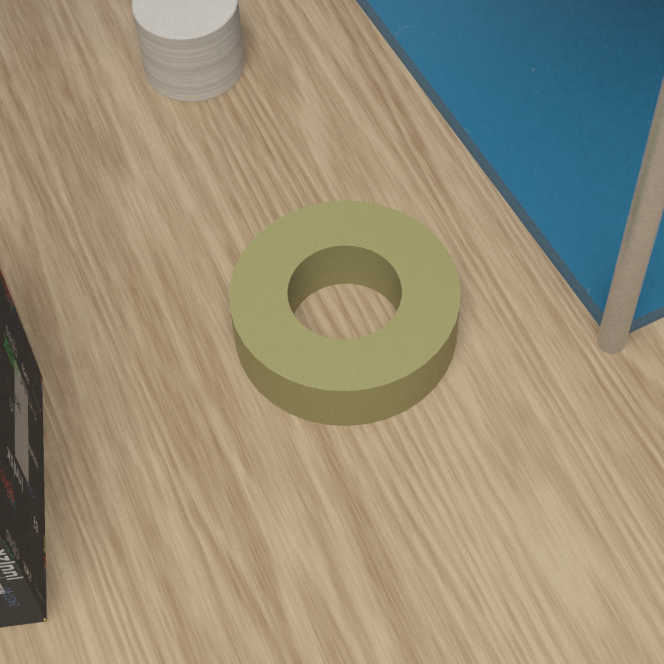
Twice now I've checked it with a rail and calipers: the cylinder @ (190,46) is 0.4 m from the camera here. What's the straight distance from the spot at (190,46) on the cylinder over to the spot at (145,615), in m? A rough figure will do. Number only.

0.17

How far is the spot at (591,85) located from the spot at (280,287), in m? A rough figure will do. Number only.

0.12

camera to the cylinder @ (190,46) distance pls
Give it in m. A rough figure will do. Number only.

0.4

